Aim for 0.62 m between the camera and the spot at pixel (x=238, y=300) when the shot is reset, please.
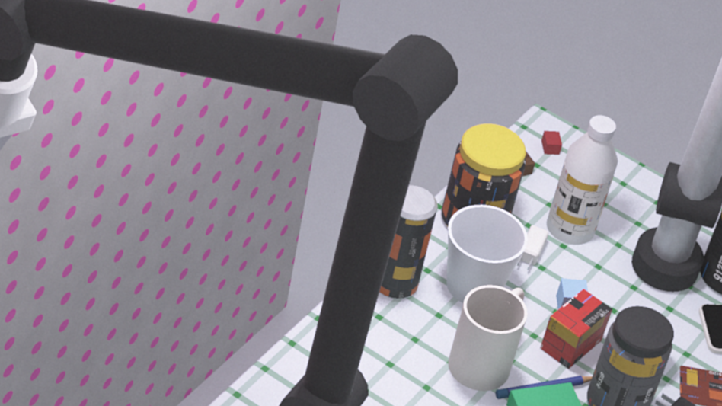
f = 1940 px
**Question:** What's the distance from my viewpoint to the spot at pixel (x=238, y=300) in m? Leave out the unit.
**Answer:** 2.82

